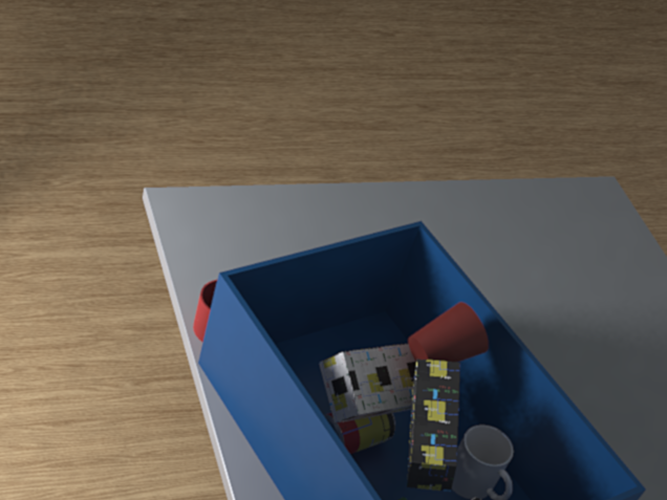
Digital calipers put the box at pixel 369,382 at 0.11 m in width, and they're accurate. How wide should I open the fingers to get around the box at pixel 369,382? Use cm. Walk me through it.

Actual span: about 11.0 cm, as given
So the width is 11.0 cm.
